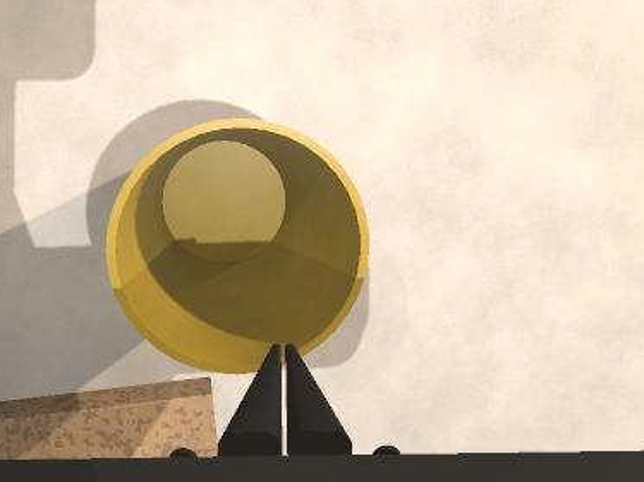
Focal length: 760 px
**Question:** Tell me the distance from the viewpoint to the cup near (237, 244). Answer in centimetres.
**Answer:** About 34.8 centimetres

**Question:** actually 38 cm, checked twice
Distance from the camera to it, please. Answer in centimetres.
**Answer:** 38 centimetres

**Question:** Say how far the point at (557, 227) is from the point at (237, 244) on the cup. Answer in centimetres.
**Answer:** About 17.2 centimetres

